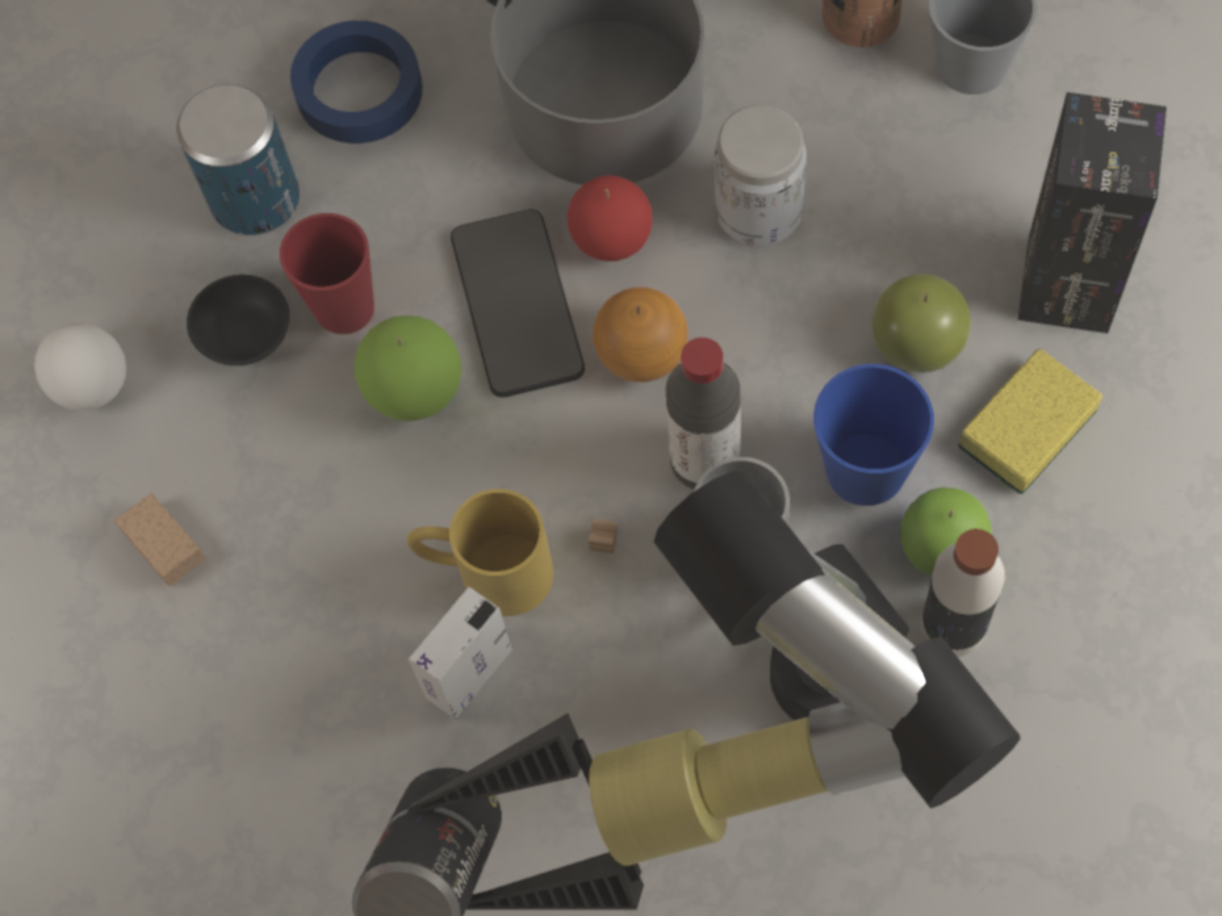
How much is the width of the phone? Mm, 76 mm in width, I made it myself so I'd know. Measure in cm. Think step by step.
Real size = 7.6 cm (your figure)
No estimate is needed, so the answer is 7.6 cm.
